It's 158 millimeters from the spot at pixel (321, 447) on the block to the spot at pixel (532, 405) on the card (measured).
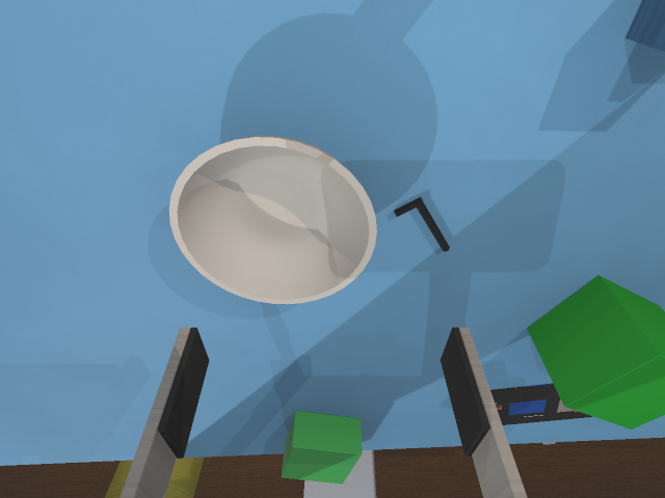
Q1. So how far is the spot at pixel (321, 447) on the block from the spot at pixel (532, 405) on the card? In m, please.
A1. 0.158

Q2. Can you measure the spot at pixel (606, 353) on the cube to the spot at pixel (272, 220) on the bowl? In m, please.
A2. 0.167

